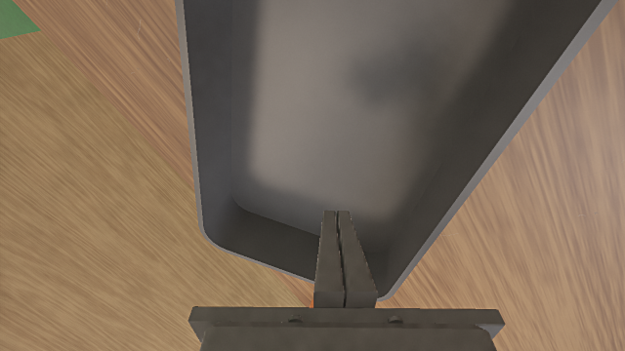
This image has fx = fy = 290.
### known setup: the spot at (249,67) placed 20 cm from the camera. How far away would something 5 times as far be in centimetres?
100 cm

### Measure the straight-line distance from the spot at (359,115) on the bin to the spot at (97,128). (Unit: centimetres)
58.4 cm

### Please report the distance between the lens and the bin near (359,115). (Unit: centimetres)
19.9 cm

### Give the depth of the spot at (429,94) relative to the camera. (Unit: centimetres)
17.9 cm

